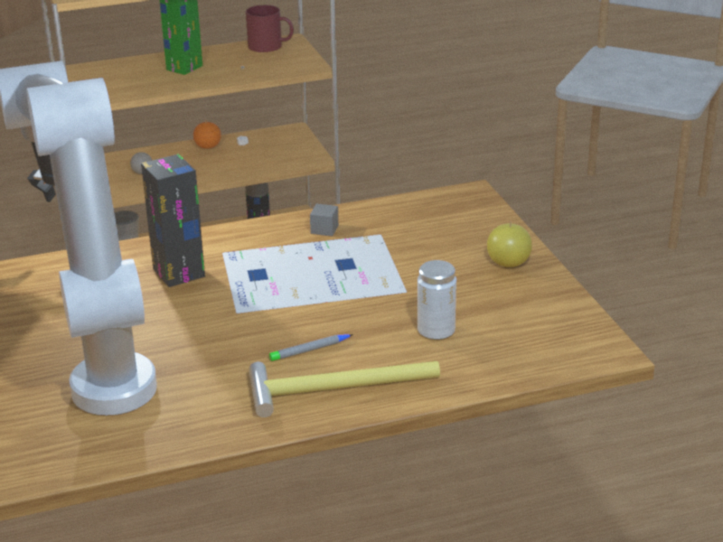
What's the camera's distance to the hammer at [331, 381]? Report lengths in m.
About 2.05 m.

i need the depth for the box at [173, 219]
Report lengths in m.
About 2.27 m.

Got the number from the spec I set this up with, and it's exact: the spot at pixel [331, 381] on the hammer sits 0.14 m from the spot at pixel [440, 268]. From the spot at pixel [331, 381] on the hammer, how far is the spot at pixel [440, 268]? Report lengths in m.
0.14 m.

